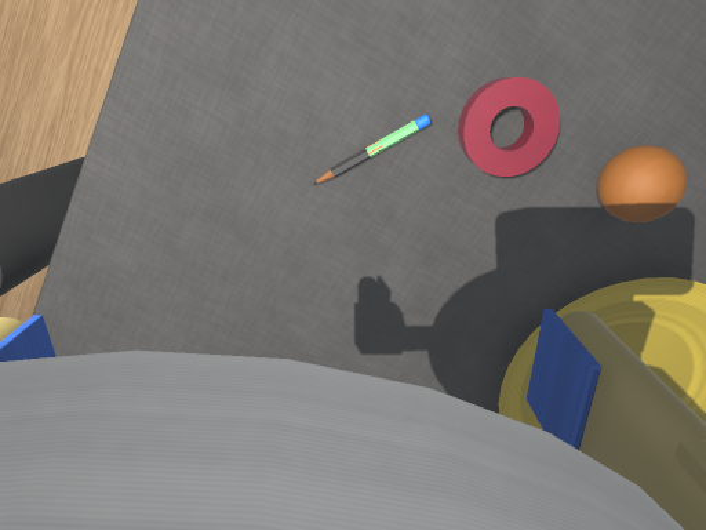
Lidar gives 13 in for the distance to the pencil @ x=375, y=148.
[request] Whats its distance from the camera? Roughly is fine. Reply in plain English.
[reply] 13 in, going by the figure you gave.
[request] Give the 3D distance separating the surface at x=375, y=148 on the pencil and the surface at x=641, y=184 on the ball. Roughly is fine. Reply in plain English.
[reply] I get 7 in.
